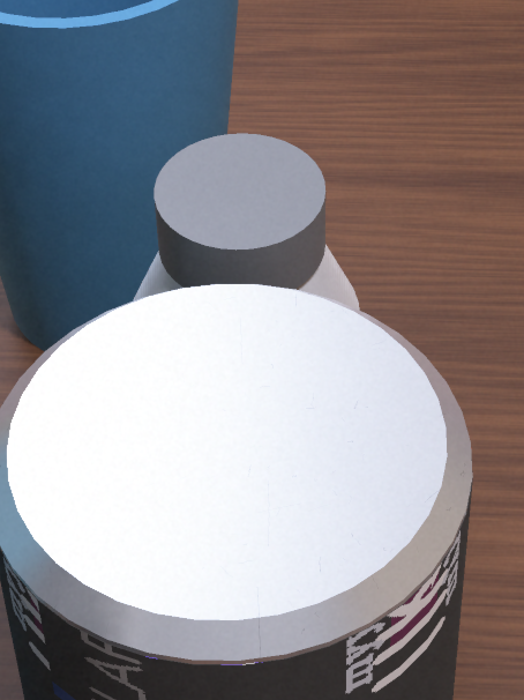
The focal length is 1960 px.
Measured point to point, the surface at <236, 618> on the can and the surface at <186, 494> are 0.023 m apart.
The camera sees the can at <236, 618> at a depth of 0.272 m.
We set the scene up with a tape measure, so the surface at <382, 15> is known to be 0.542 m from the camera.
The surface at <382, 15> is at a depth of 0.542 m.
